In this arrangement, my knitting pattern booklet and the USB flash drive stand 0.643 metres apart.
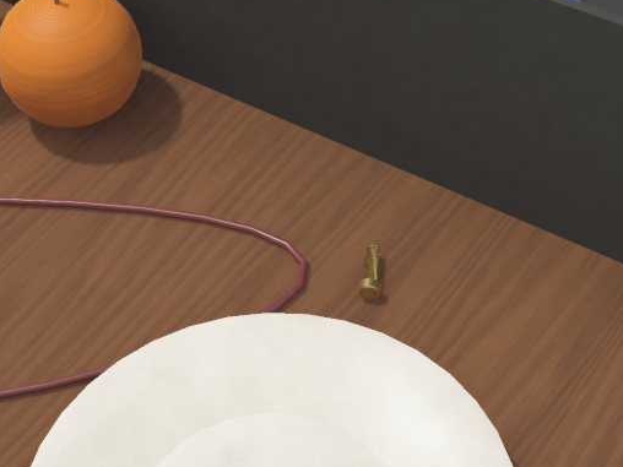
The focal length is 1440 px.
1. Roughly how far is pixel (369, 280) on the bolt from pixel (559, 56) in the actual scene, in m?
0.117 m
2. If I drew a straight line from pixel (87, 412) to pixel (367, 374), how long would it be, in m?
0.106 m
